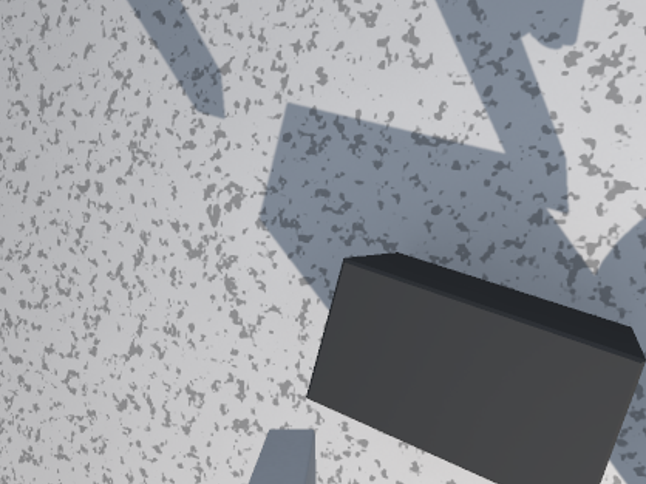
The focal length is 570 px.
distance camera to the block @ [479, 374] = 12 cm
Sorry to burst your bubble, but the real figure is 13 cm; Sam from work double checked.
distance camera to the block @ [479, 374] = 13 cm
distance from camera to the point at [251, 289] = 21 cm
